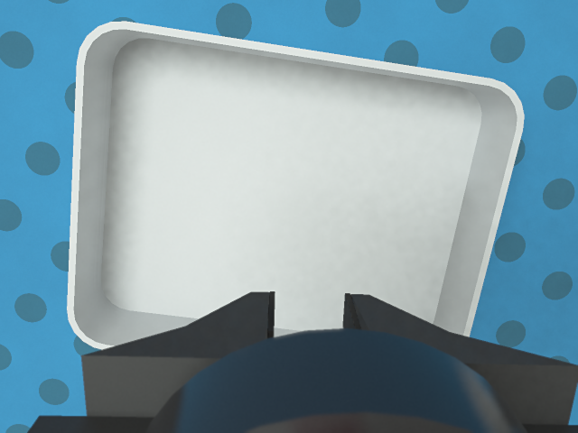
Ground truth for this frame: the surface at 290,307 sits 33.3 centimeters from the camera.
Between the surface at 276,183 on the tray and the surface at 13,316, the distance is 19.7 centimeters.
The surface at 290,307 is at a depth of 33.3 centimeters.
